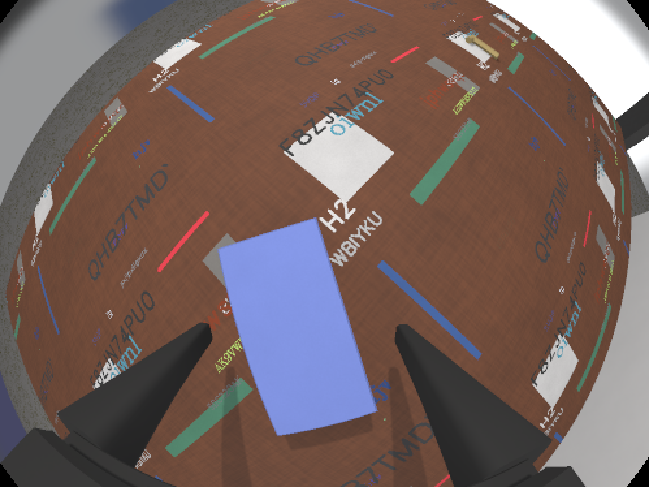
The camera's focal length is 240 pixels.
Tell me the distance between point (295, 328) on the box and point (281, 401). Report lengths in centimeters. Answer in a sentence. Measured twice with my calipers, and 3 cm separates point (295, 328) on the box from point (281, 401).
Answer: As the crow flies, point (295, 328) on the box to point (281, 401) is 3 cm.
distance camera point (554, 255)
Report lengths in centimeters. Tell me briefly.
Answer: Point (554, 255) is at a depth of 11.1 cm.
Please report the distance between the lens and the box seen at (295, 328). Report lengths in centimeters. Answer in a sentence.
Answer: Along the camera's viewing axis, the box seen at (295, 328) is 8.3 cm out.
